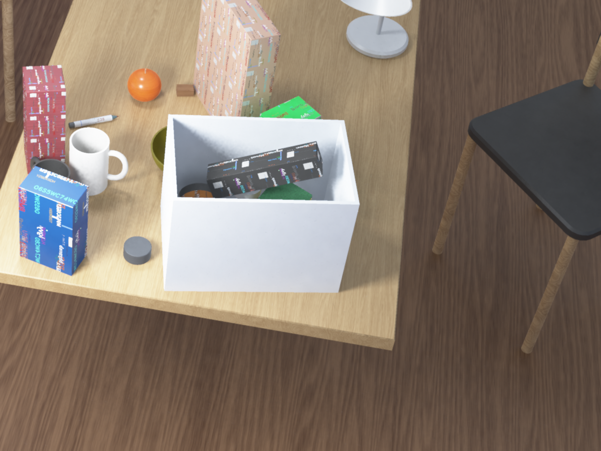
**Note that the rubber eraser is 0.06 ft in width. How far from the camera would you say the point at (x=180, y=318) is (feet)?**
Roughly 10.9 ft.

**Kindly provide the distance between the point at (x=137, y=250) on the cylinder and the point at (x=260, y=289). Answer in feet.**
Roughly 0.7 ft.

